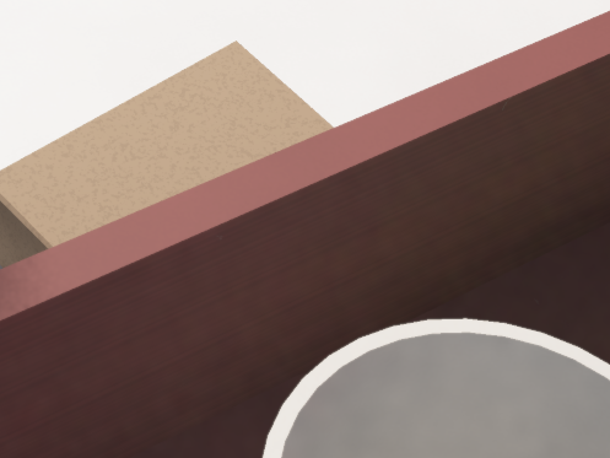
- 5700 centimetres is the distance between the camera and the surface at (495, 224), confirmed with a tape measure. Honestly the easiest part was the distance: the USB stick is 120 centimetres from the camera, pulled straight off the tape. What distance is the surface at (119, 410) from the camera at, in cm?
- It's 40 centimetres away.
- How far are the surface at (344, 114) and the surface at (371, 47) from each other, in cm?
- Roughly 3 centimetres in a straight line.
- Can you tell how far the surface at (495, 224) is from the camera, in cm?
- 5700 centimetres can't be right. It looks like about 44 centimetres.
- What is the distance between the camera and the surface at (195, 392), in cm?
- Looks like 41 centimetres.
